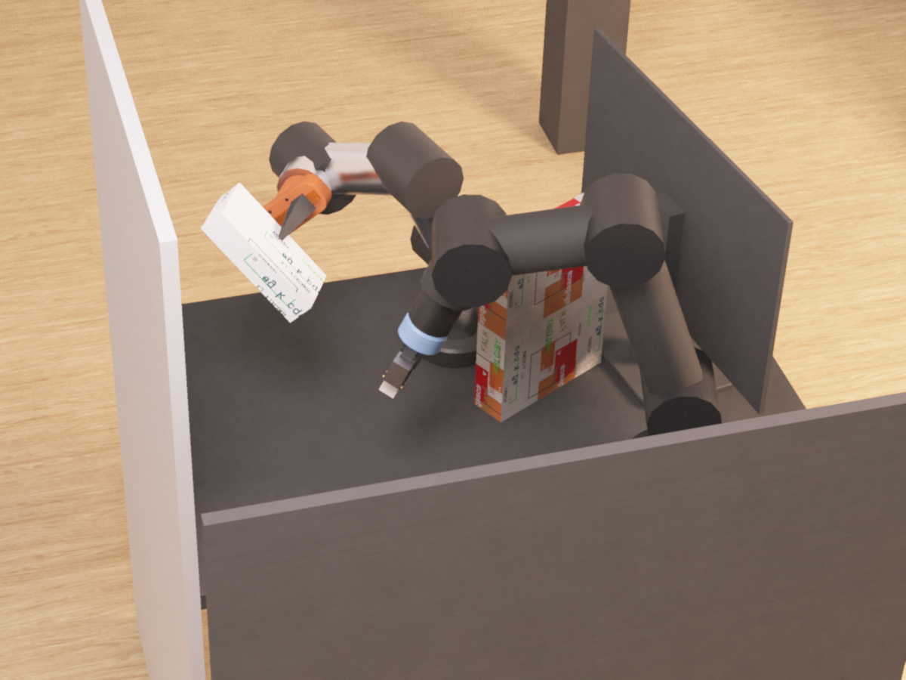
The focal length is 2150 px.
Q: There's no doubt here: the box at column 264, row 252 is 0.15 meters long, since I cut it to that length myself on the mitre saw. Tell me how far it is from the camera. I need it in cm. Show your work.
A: True span = 15.0 cm (as stated)
Endpoints: (217, 202), (312, 304)
Span in pixels = √((312 − 217)² + (304 − 202)²) = 139 px
Depth = focal length × true span ÷ span in pixels = 2150 × 15.0 ÷ 139 = 232.0 cm
